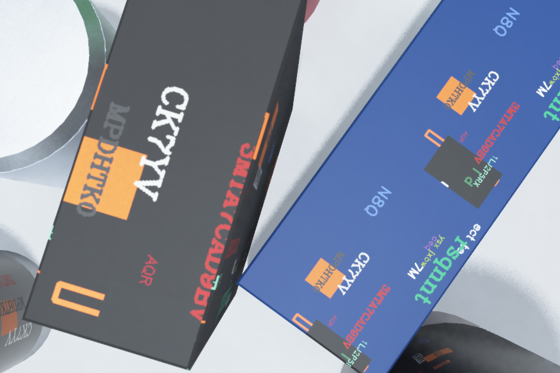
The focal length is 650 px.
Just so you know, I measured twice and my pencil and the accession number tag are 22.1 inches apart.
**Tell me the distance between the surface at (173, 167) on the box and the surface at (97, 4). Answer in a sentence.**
The 3D distance between the surface at (173, 167) on the box and the surface at (97, 4) comes to 7.9 inches.

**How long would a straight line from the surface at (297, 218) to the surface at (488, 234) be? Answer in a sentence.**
A straight line from the surface at (297, 218) to the surface at (488, 234) would be 5.2 inches long.

